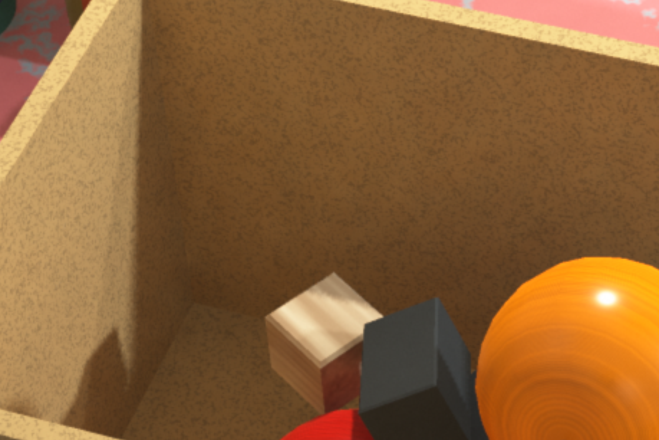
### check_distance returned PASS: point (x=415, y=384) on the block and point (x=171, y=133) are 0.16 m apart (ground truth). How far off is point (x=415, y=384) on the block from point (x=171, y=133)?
0.16 m

